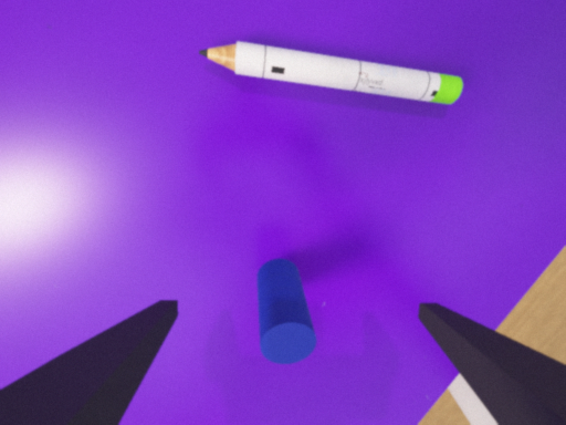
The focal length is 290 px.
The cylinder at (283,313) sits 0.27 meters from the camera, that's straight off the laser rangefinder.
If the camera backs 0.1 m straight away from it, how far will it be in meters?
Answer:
0.37 m
